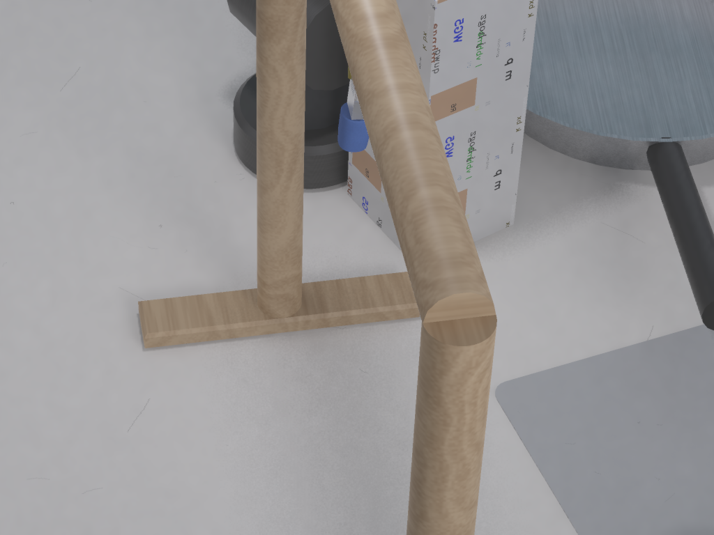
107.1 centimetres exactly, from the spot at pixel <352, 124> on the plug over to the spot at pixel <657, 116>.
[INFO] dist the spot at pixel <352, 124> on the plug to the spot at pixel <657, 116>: 107.1 centimetres
